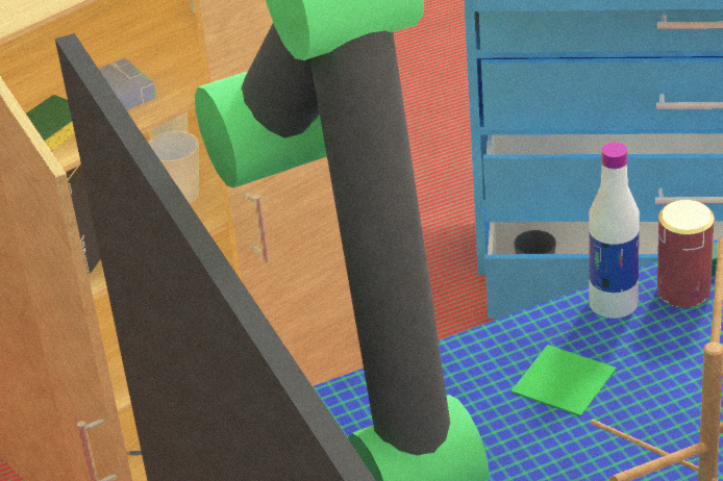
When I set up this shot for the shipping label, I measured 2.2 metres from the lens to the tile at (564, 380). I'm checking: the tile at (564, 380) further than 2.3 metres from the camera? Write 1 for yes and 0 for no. 0
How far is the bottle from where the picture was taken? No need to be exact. ~2.2 metres
